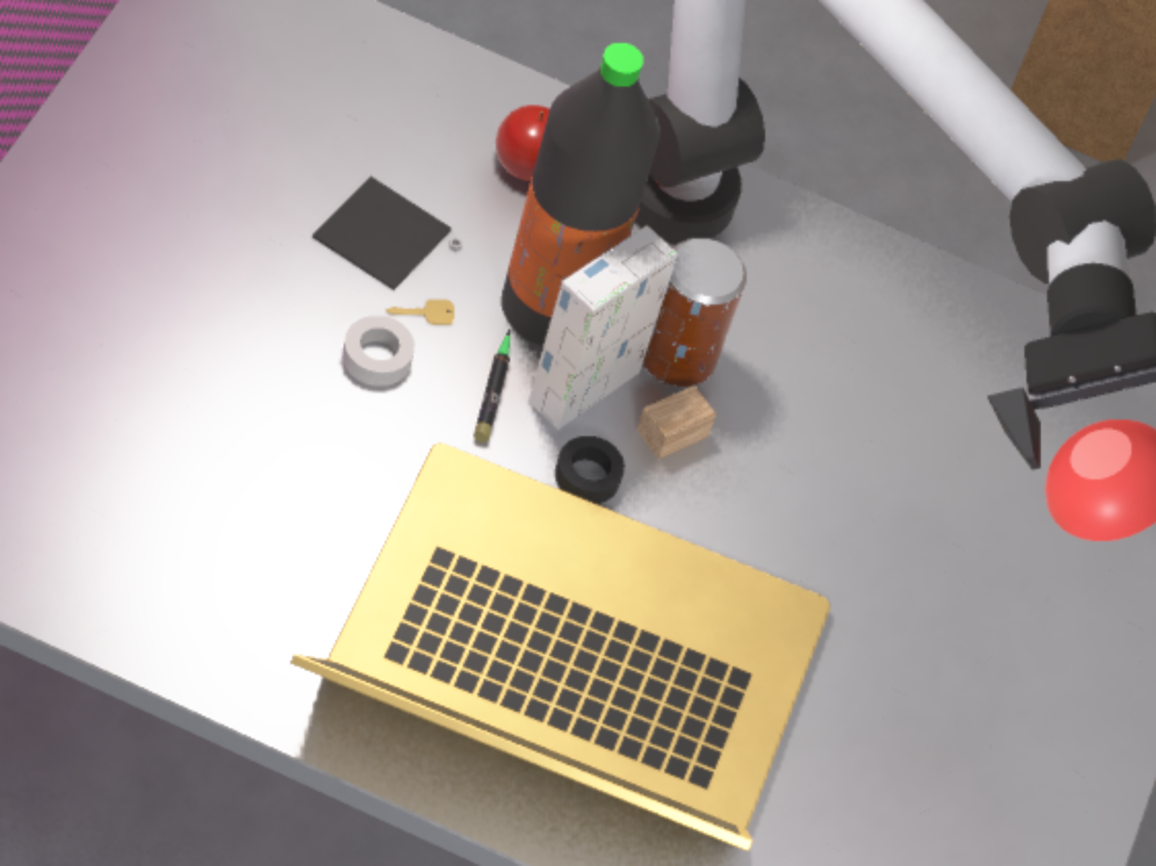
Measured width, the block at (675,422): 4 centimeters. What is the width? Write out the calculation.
Real span ≈ 4.0 cm (your figure)
No estimate is needed, so the answer is 4.0 cm.
